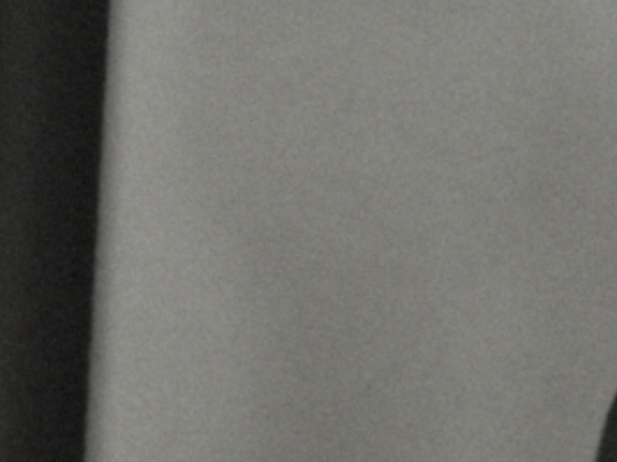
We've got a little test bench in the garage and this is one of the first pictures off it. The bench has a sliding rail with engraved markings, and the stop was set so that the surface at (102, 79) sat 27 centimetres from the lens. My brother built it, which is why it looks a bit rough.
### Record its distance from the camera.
27 centimetres.

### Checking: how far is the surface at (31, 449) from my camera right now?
About 23.8 centimetres.

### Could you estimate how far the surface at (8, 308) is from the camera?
About 24.5 centimetres.

